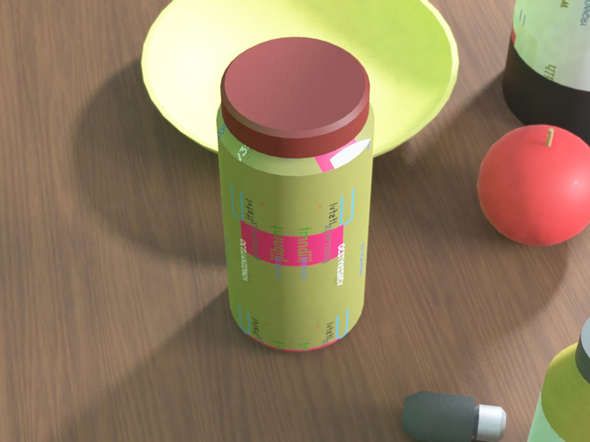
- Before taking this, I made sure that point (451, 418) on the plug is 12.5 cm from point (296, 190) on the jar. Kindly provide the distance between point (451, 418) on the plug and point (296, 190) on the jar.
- 12.5 cm
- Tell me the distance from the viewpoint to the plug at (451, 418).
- Around 50.7 cm
